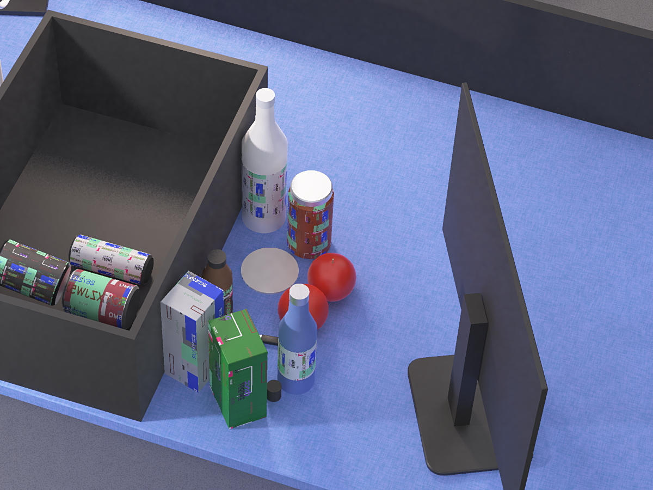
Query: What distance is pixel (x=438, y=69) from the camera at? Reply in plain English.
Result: Measured from the camera, pixel (x=438, y=69) is 3.26 m away.
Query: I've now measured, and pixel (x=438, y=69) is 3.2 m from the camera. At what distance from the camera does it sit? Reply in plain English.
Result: Seen from the camera, pixel (x=438, y=69) lies at a depth of 3.2 m.
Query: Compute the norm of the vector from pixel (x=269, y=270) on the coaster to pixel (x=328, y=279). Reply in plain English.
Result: As the crow flies, pixel (x=269, y=270) on the coaster to pixel (x=328, y=279) is 0.13 m.
